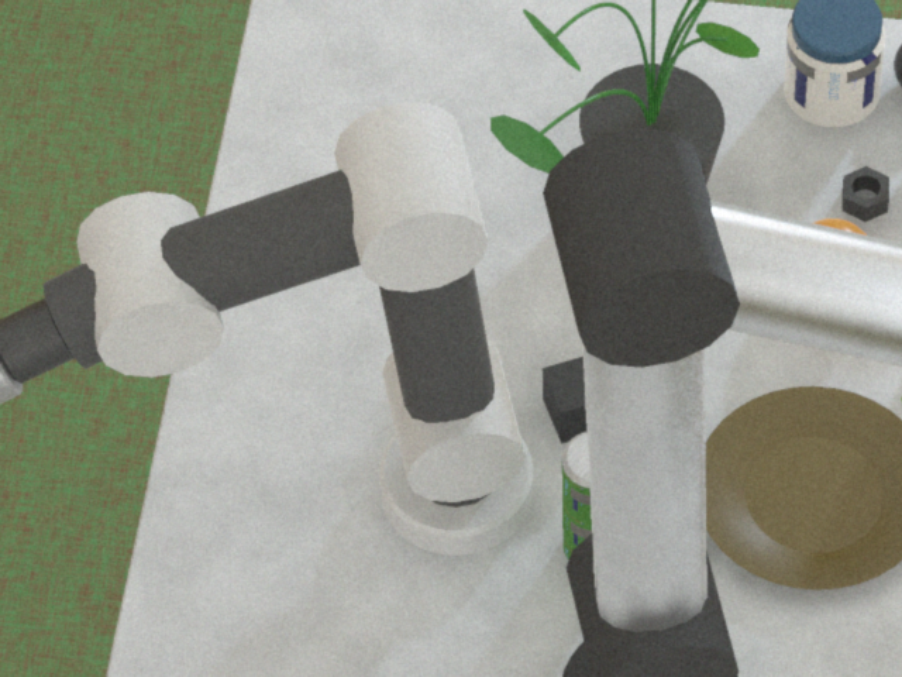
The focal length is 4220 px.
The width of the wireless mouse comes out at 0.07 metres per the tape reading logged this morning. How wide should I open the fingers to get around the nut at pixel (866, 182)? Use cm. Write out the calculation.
Distance ~ 353.7 cm
Endpoints: (843, 194), (888, 194)
Size in pixels = 888 - 843 = 45 px
Real size = distance * size in pixels / focal length = 353.7 * 45 / 4220 = 3.8 cm
